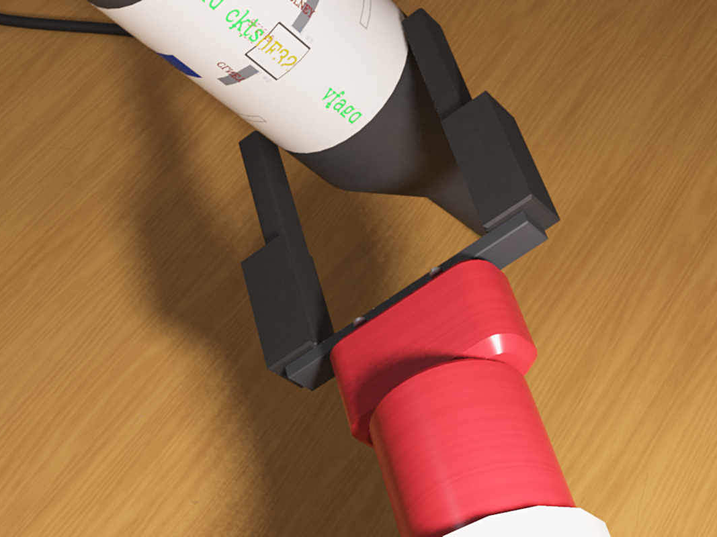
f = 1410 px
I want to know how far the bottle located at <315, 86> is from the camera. 53.7 cm
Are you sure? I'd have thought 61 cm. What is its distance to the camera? 53.7 cm
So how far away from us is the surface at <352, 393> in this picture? 48.7 cm
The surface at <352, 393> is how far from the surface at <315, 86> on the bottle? 12.4 cm
